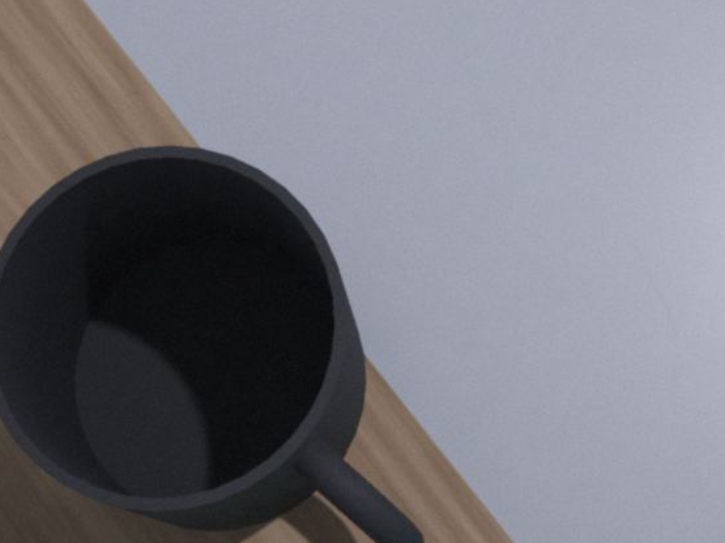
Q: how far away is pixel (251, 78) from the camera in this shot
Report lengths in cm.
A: 50 centimetres
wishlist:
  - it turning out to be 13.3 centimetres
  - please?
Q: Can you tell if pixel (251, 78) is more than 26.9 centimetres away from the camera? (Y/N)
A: Y
